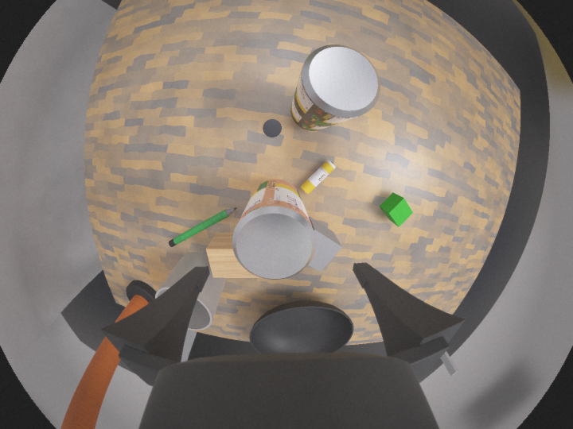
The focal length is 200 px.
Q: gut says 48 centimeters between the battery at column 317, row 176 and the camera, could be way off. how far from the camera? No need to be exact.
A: The camera is separated from the battery at column 317, row 176 by 24 centimeters.
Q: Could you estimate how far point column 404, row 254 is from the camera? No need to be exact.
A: The z-distance from the camera to point column 404, row 254 is 30 centimeters.
